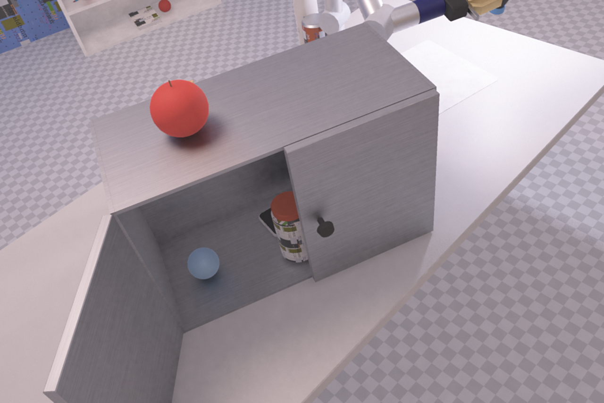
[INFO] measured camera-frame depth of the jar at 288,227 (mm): 922
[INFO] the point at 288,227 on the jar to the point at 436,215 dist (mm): 298
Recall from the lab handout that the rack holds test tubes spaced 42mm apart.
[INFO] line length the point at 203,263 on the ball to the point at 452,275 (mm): 934
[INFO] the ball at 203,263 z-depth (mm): 966
